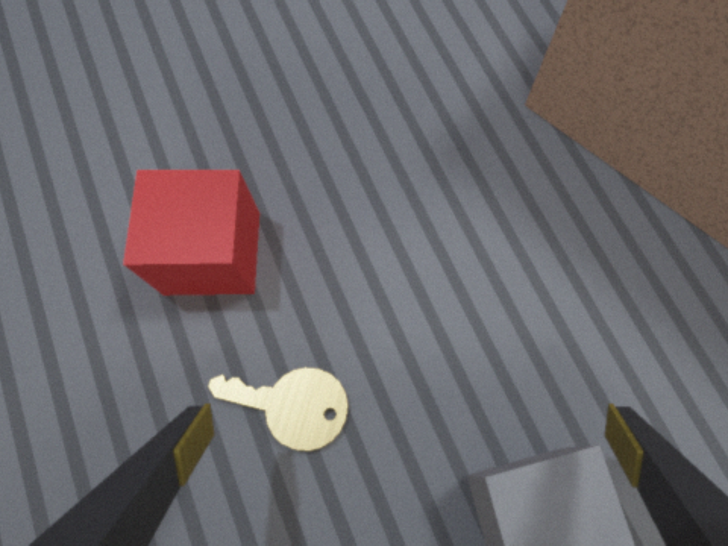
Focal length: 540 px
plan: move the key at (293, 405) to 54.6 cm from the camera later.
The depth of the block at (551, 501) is 13.2 cm.
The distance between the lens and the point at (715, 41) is 13.5 cm.
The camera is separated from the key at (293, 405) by 16.9 cm.
